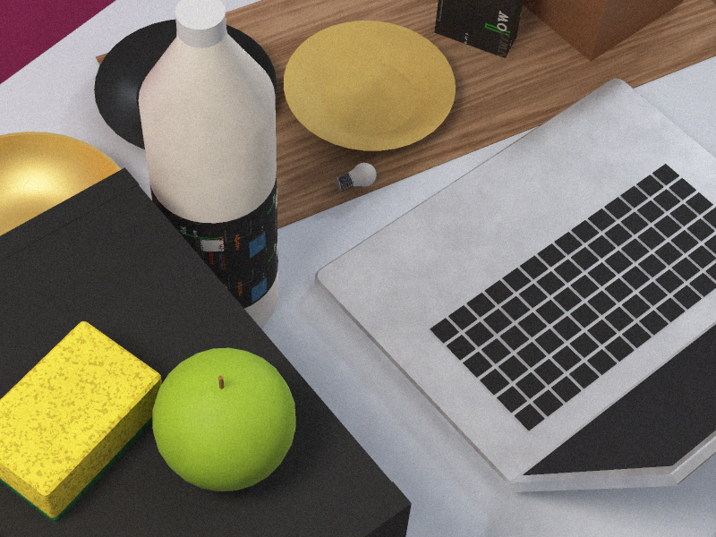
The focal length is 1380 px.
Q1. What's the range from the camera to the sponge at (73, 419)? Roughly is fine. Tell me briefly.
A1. Roughly 75 cm from the viewpoint.

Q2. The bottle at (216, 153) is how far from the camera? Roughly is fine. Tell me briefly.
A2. Estimated at 87 cm.

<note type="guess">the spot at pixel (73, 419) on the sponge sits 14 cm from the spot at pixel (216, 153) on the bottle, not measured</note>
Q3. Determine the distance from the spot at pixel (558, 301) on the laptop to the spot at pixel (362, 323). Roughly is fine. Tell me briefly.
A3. Straight line: 15 cm.

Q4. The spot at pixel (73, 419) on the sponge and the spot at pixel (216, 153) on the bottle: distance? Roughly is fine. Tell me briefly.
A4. About 21 cm, straight-line.

